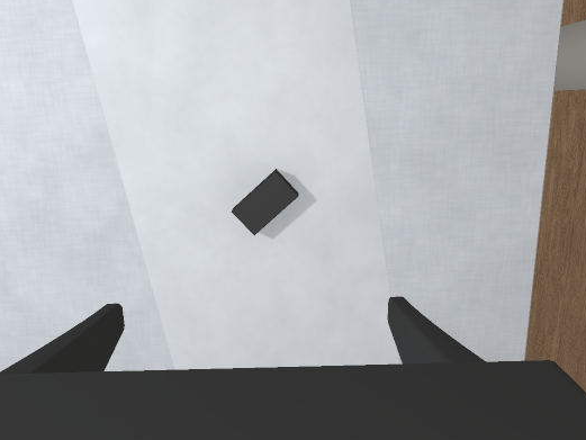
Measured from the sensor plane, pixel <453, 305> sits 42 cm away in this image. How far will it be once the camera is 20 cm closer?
That would be 22 cm.
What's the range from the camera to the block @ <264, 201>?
Depth: 37.8 cm.
